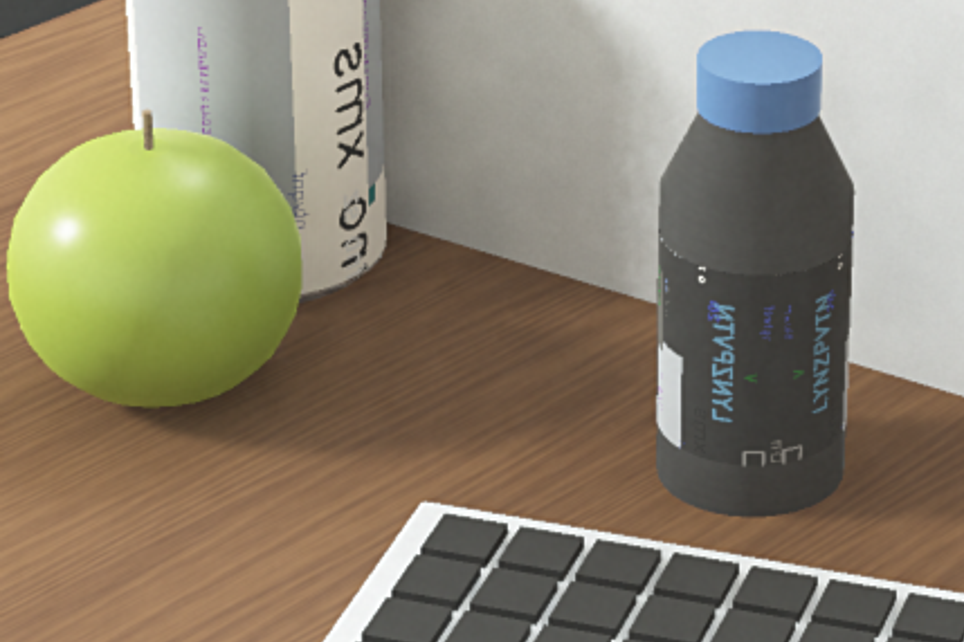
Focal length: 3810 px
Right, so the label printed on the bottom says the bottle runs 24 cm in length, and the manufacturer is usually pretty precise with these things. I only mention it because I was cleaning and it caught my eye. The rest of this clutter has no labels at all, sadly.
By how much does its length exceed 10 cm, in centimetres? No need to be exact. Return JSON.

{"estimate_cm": 14}

